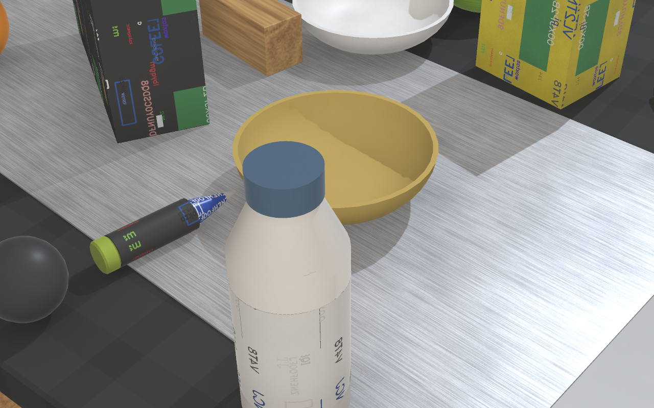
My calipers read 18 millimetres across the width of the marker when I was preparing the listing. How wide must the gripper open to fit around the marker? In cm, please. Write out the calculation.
Actual size: about 1.8 cm (from the question)
No estimate is needed, so the answer is 1.8 cm.
